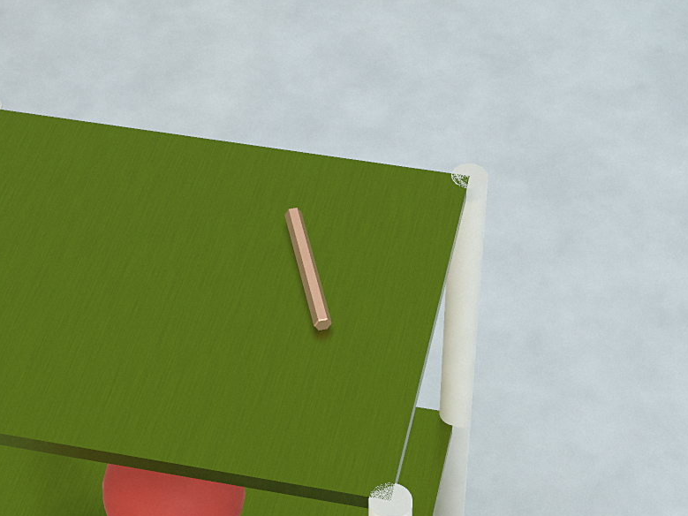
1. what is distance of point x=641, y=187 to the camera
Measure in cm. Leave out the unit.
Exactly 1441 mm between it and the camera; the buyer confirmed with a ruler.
144.1
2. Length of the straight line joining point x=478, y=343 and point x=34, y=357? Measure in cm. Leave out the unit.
57.7
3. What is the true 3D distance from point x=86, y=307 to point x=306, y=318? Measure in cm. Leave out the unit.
10.4
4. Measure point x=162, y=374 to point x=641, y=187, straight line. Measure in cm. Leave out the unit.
73.5
